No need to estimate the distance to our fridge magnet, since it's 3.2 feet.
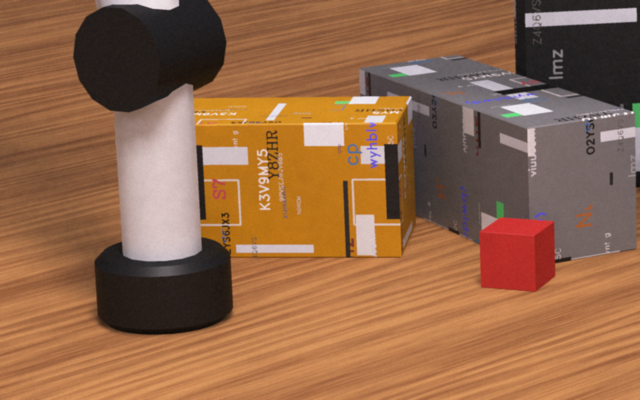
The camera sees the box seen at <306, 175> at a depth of 4.6 feet.
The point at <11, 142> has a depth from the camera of 5.7 feet.
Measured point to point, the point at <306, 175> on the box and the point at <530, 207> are 0.4 feet apart.
